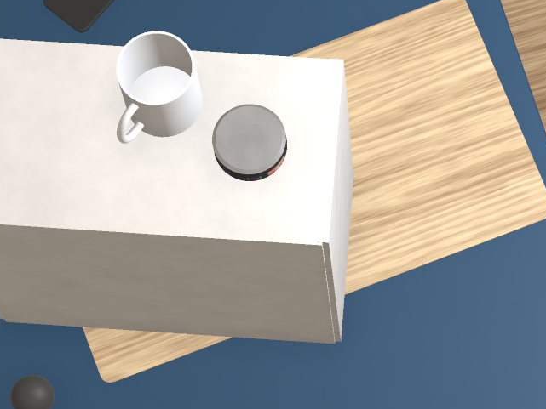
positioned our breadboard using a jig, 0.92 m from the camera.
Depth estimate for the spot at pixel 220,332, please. 3.76 m
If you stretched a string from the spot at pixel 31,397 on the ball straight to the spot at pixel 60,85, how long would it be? 0.5 m
